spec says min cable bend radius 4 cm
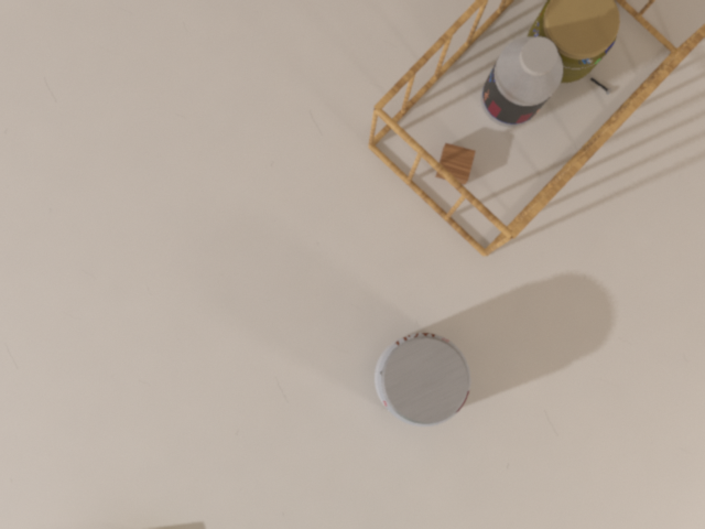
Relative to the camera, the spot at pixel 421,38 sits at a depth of 117 cm.
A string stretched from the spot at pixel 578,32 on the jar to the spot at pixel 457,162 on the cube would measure 16 cm.
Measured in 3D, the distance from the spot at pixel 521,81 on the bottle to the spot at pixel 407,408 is 30 cm.
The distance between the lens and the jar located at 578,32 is 107 cm.
